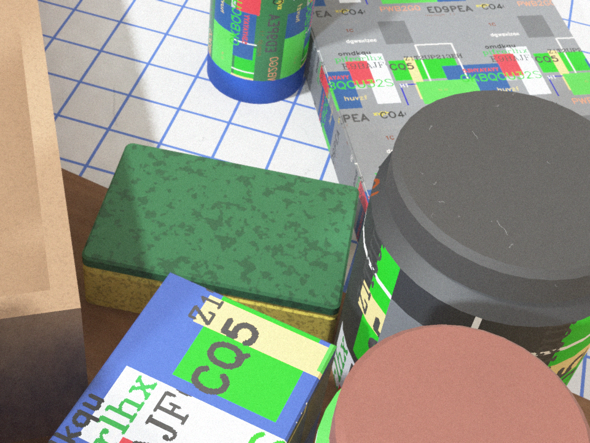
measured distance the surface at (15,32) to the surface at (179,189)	6.2 inches
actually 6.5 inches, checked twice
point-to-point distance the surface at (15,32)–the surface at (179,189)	6.5 inches
